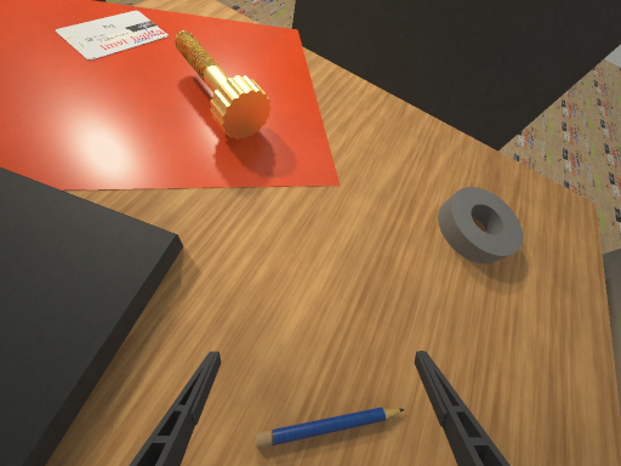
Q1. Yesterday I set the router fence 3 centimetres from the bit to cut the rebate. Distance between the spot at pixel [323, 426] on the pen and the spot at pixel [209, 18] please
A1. 42.5 centimetres.

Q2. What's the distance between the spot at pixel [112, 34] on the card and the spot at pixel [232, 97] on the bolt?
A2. 18.5 centimetres.

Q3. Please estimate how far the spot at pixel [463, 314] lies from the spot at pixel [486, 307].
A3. 2.5 centimetres.

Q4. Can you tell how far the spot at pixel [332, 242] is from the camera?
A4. 21.8 centimetres.

